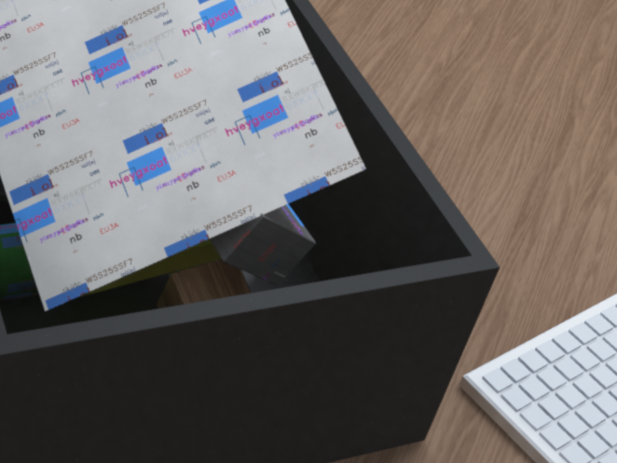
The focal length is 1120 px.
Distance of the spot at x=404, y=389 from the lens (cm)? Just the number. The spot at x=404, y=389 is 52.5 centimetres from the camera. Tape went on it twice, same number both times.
52.5
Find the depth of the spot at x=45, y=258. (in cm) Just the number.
49.3
